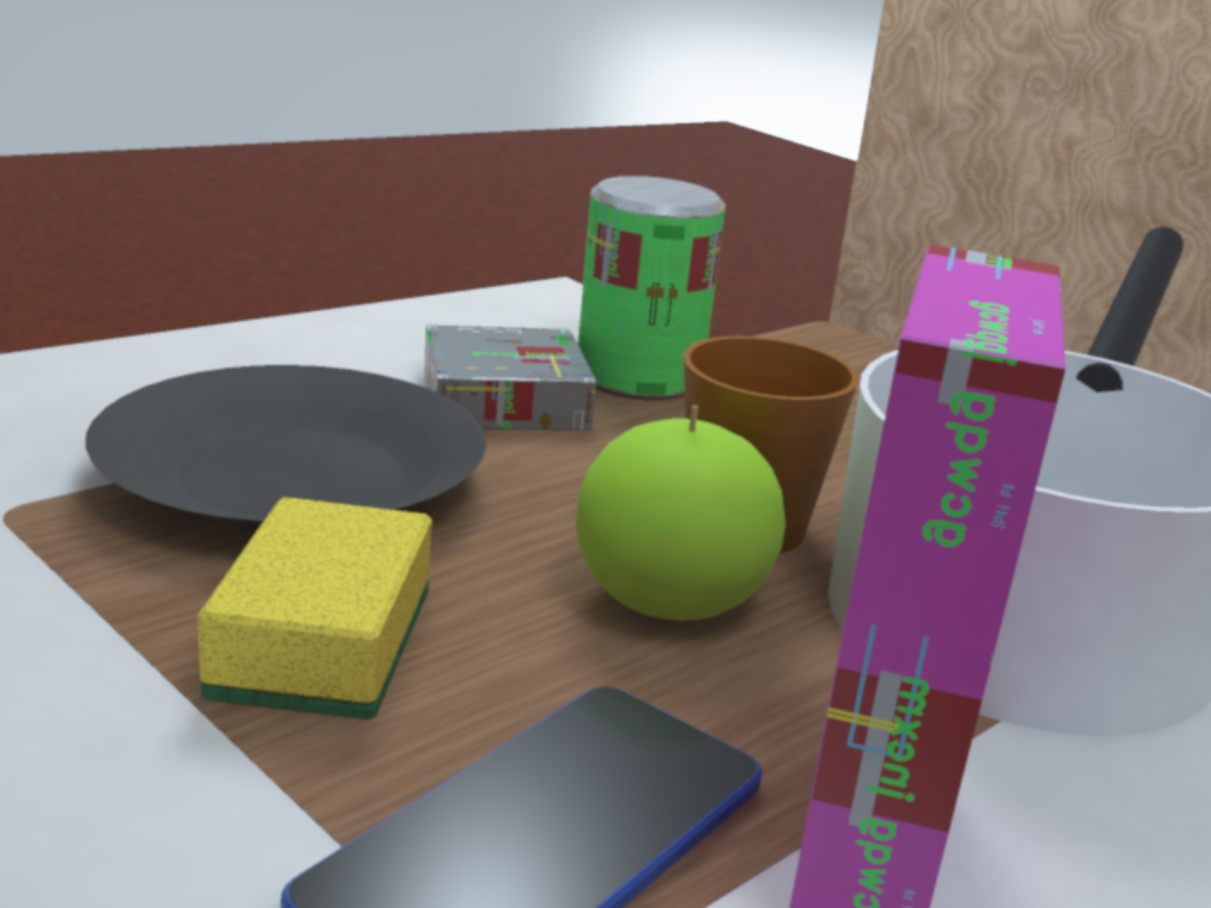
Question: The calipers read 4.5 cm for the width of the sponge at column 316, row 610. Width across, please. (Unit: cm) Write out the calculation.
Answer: Actual size ≈ 4.5 cm (given)
So the width is 4.5 cm.
